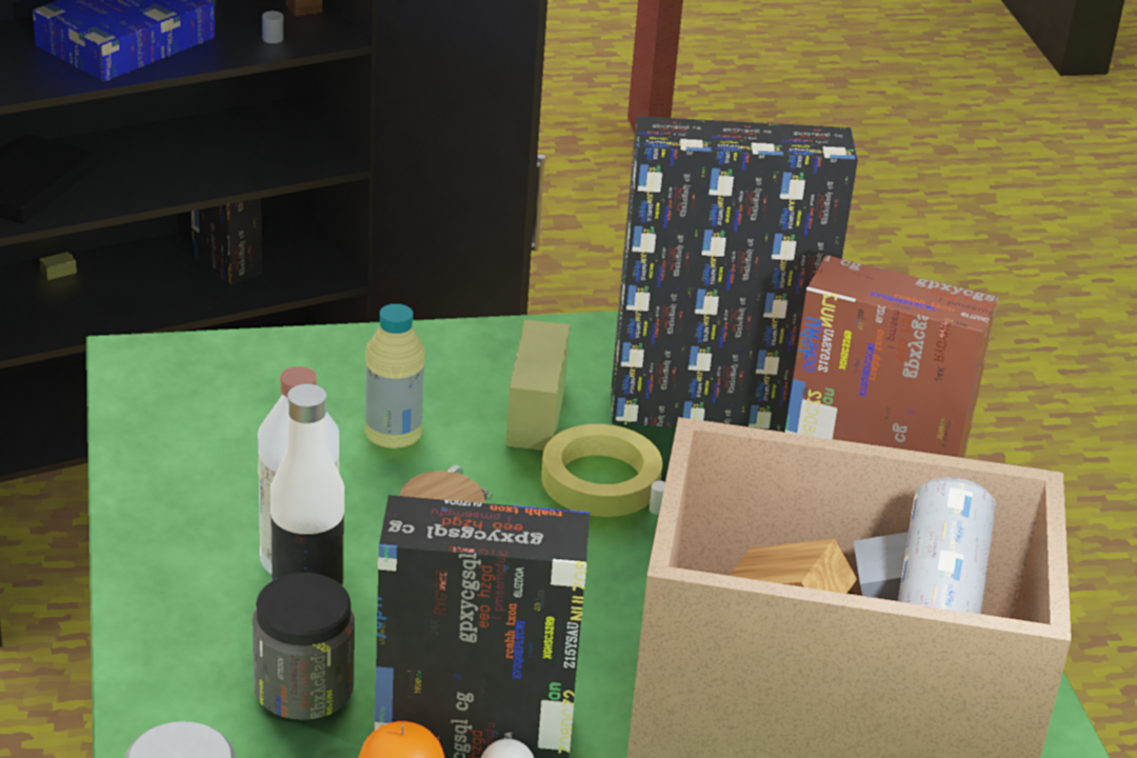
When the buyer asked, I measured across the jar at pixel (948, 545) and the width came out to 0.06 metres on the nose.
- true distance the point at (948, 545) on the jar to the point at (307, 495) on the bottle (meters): 0.51
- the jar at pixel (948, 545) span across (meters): 0.06
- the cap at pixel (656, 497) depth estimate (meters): 2.04
